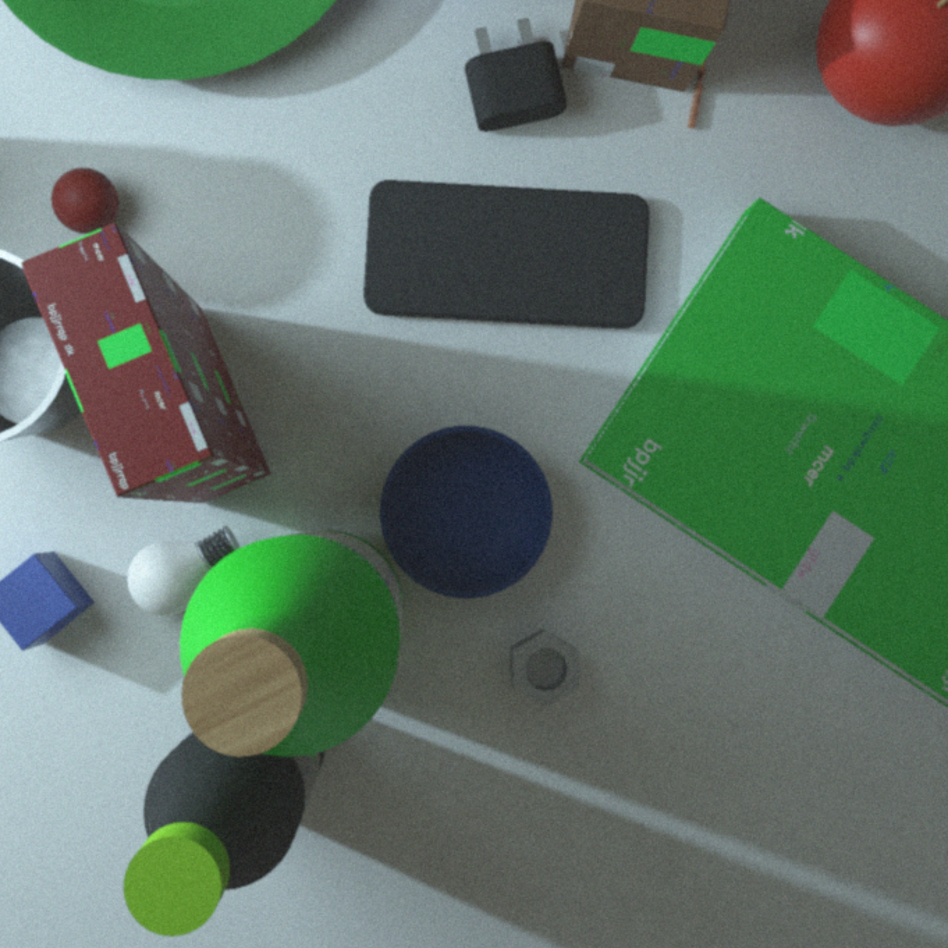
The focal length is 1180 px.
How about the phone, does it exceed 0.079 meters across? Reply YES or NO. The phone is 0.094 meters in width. YES.
